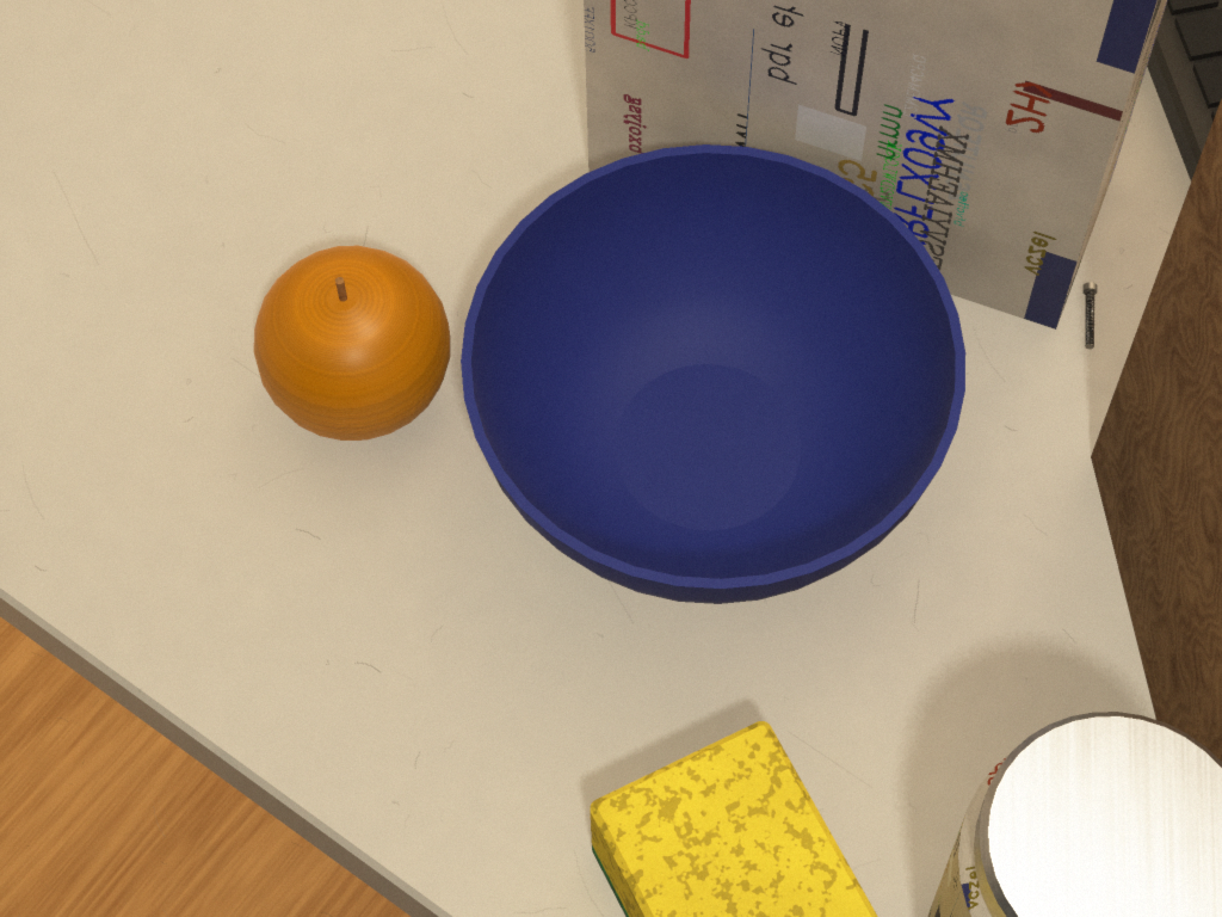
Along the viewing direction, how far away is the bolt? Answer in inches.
31.5 inches
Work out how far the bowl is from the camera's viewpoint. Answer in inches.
31 inches
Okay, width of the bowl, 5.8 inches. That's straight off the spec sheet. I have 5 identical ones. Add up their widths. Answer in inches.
29 inches
